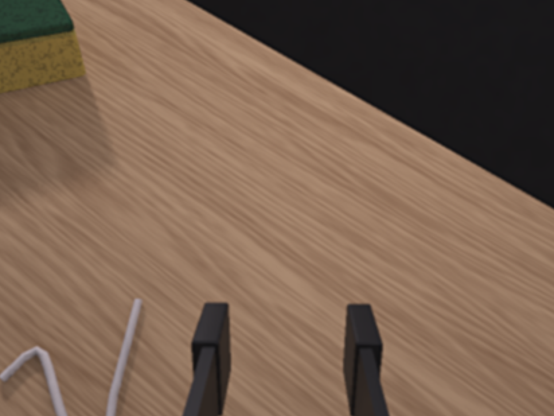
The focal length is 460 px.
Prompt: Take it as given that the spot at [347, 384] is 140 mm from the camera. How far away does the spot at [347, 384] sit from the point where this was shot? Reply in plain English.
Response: It's 140 mm.

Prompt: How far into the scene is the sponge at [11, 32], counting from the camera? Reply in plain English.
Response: That's 283 mm.

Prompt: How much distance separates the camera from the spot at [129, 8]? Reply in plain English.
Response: 383 mm.

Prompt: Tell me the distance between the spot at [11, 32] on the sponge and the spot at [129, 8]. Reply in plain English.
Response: Straight line: 122 mm.

